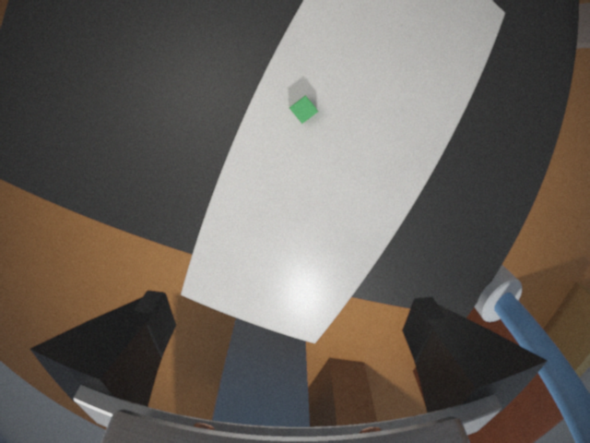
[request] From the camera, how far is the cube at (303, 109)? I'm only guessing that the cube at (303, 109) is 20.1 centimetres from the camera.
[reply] Roughly 23.3 centimetres from the viewpoint.
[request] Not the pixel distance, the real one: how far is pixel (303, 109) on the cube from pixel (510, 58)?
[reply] 28.3 centimetres or so.
